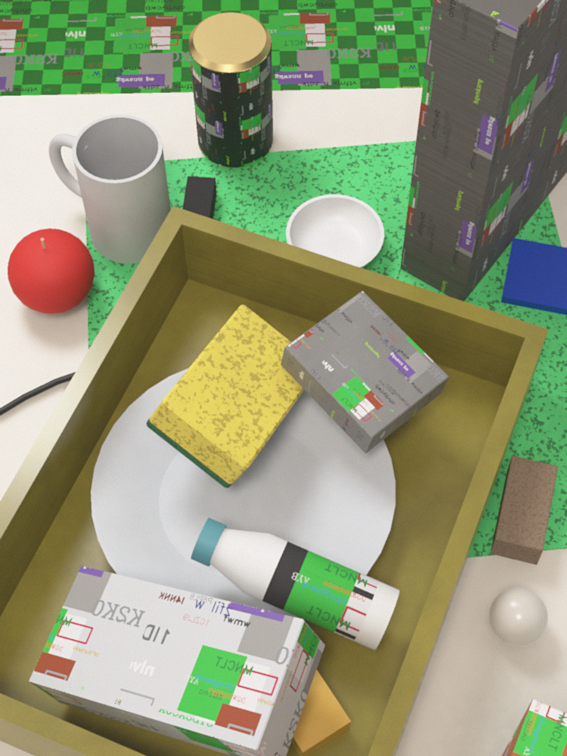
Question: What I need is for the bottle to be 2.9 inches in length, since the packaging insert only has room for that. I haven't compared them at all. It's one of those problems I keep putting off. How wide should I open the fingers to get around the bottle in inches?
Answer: 1.6

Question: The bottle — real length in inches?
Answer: 5.3

